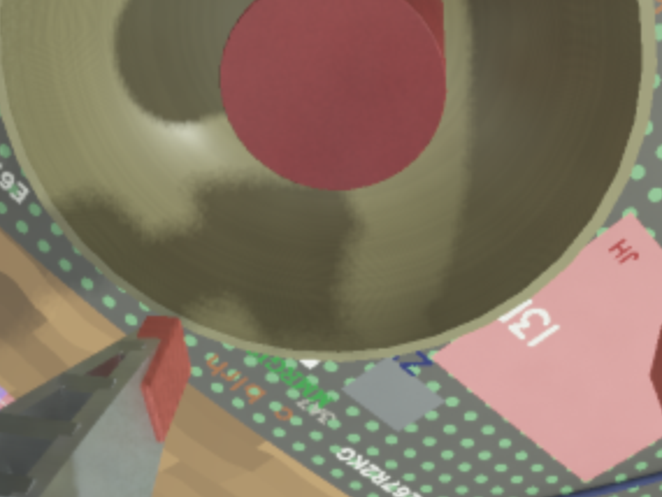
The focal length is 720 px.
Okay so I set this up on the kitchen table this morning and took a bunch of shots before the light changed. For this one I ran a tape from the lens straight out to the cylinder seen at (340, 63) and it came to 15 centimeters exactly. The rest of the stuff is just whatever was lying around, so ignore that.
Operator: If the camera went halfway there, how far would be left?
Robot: 7.5 centimeters
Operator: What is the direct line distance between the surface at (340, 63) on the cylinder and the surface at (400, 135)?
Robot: 2.1 centimeters
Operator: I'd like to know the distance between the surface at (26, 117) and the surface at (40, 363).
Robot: 17.3 centimeters
